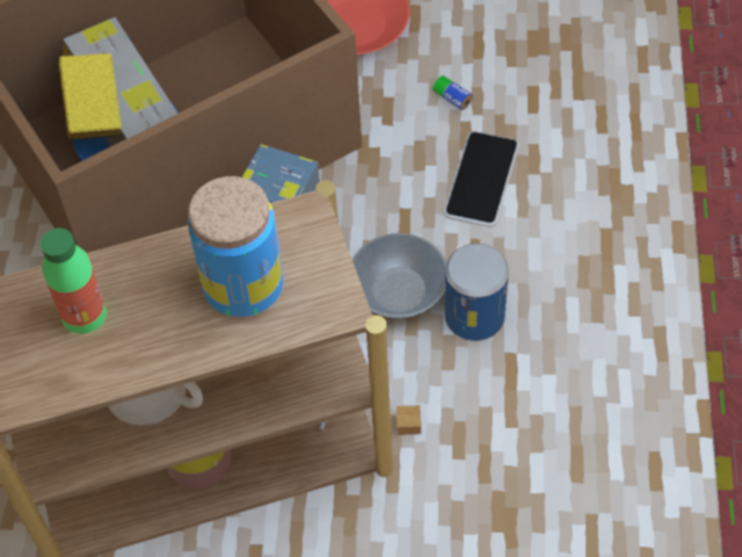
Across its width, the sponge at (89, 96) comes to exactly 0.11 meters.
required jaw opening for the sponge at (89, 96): 0.11 meters
